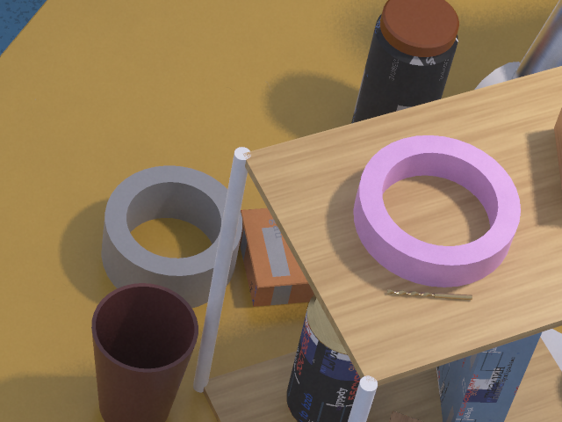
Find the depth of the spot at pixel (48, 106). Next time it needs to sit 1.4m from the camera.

approximately 1.65m

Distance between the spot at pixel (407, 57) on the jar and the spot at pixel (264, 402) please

approximately 0.3m

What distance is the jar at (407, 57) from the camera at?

approximately 1.56m

